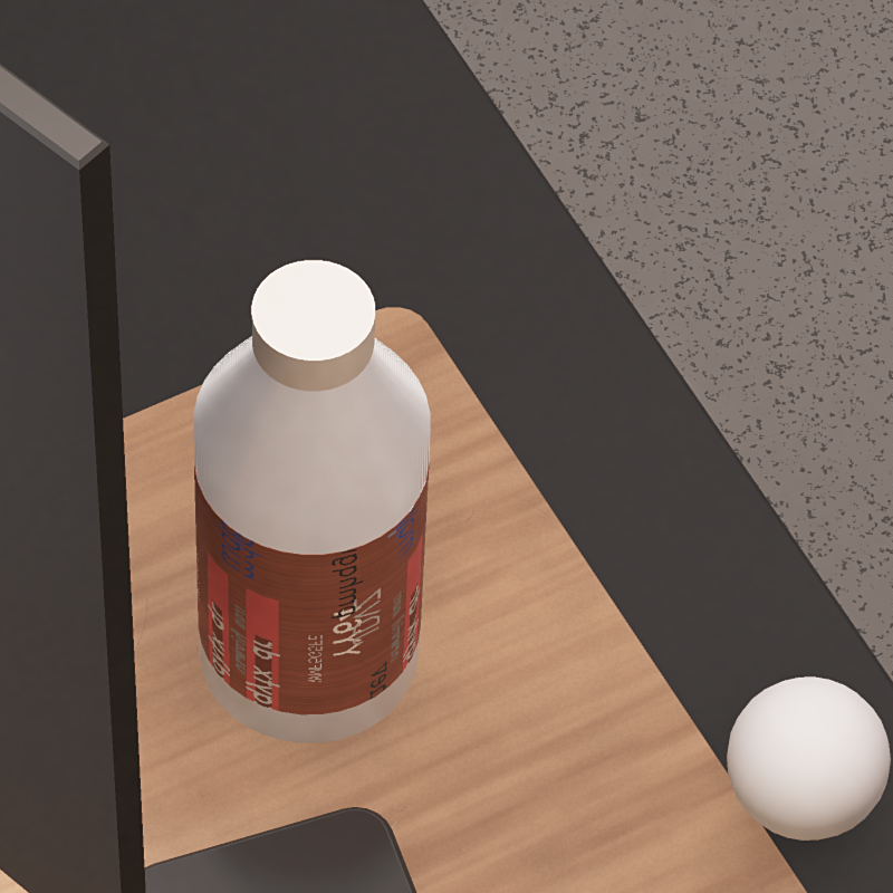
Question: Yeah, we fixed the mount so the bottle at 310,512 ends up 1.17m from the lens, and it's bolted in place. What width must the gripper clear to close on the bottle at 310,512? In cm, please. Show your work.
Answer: Distance = 117.0 cm (your figure)
Edges: (195, 501), (426, 501)
Size in pixels = 426 − 195 = 231 px
Focal length ≈ 4510 px
True size = distance × size in pixels / focal length = 117.0 × 231 / 4510 = 6.0 cm
